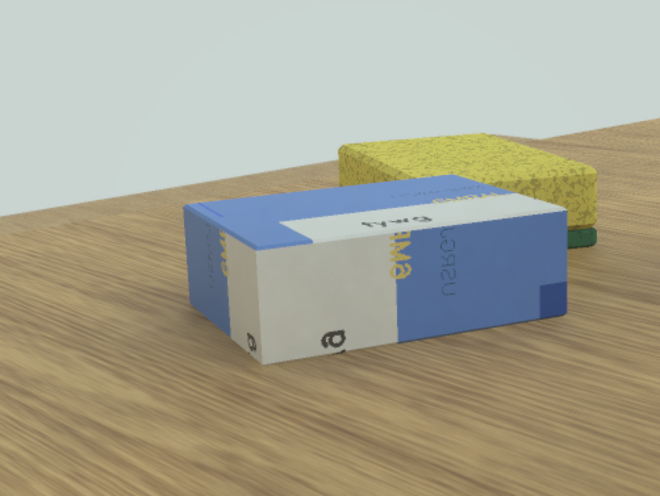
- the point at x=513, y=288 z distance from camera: 315 mm
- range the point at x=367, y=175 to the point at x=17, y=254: 124 mm
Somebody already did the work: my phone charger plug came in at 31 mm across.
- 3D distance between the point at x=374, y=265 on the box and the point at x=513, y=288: 41 mm
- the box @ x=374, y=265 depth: 298 mm
